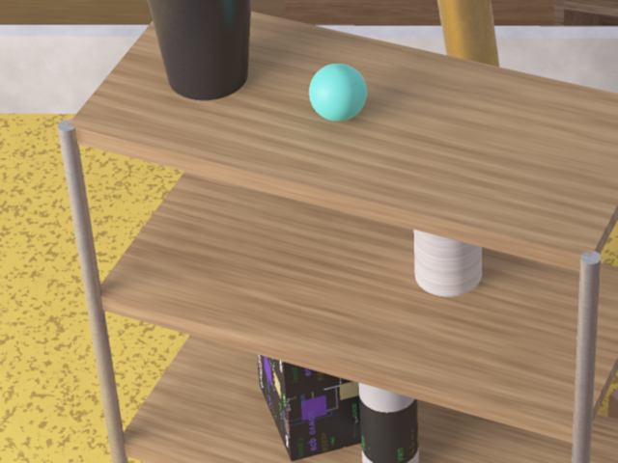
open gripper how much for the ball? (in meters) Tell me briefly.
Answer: It's about 0.04 m across.
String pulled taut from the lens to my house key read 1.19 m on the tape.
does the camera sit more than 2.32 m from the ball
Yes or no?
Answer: No.
